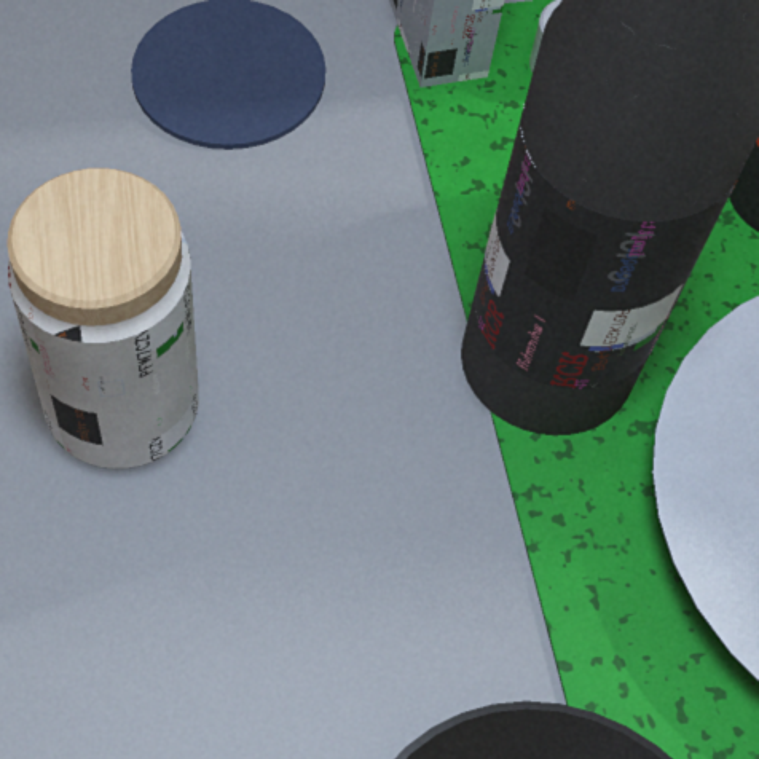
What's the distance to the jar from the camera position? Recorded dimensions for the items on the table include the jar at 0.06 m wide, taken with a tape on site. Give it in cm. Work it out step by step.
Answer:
Physical span = 6.0 cm (given)
Endpoints: (19, 323), (194, 312)
Span in the image = sqrt((194 - 19)^2 + (323 - 312)^2) = 175 px
Focal length: about 1340 px
Depth = focal length * physical span / span in the image = 1340 * 6.0 / 175 = 45.9 cm
